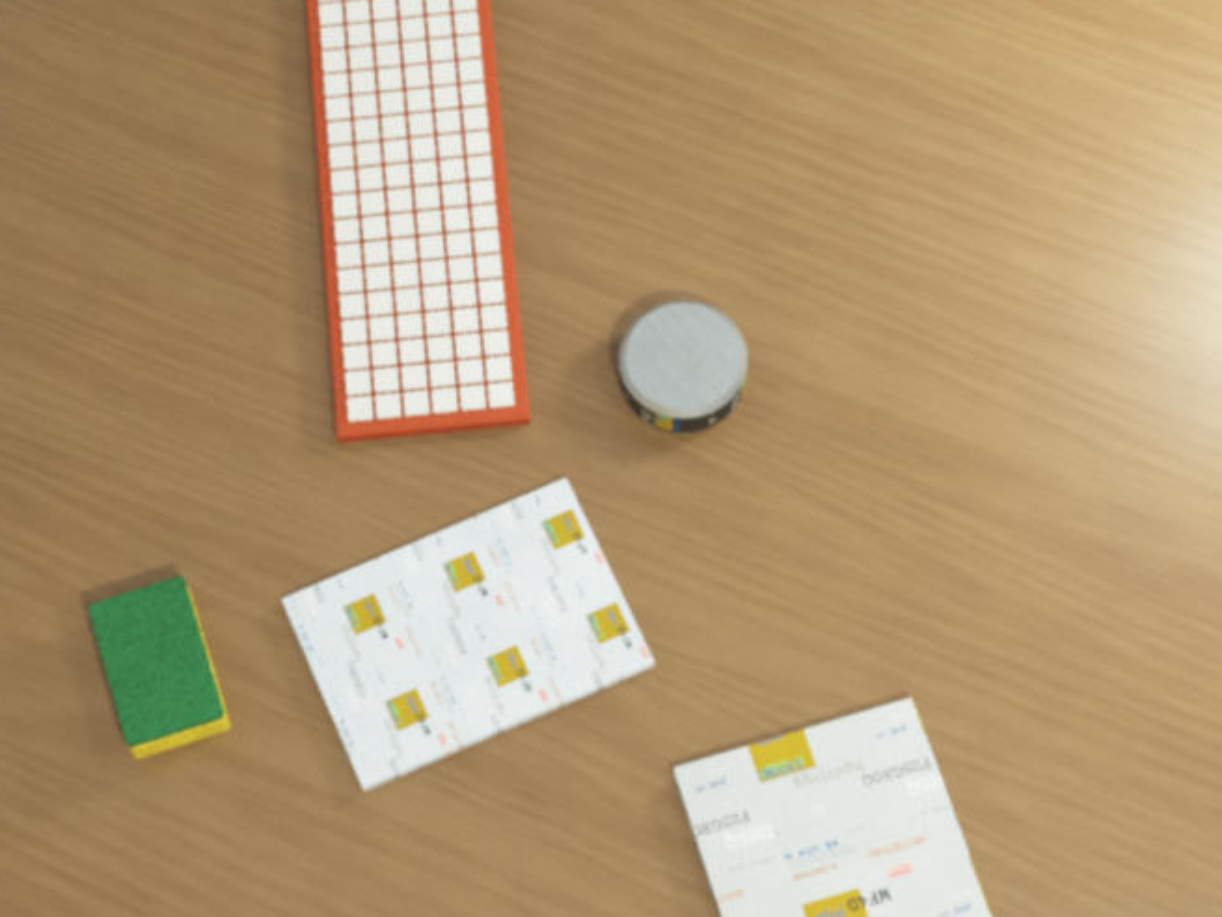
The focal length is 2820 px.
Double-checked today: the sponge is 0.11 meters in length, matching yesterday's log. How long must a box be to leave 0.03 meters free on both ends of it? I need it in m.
0.17

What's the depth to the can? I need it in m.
1.91

